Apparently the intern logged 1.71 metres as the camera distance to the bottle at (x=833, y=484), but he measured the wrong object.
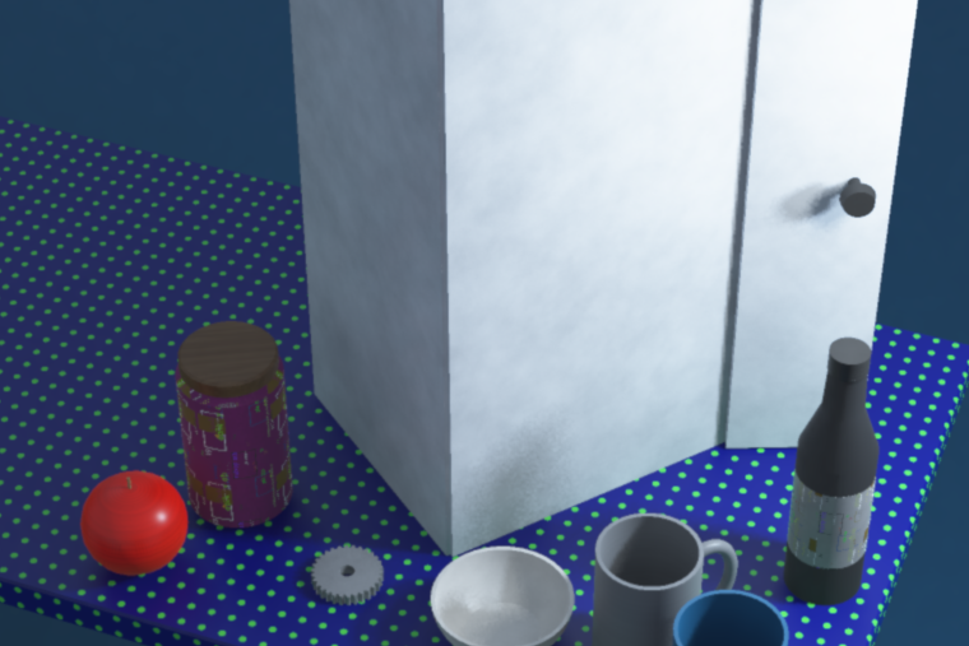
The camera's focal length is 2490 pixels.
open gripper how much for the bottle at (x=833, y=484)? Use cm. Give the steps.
Distance ≈ 182.5 cm
Opposite edges: (794, 466), (874, 475)
Span in pixels = √((874 - 794)² + (475 - 466)²) = 81 px
True span = distance · span in pixels / focal length = 182.5 · 81 / 2490 = 5.9 cm
